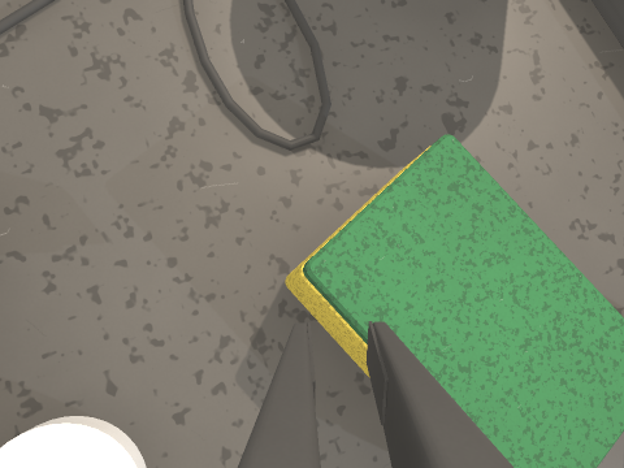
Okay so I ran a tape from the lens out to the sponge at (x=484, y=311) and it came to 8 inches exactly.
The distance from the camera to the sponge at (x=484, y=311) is 8 inches.
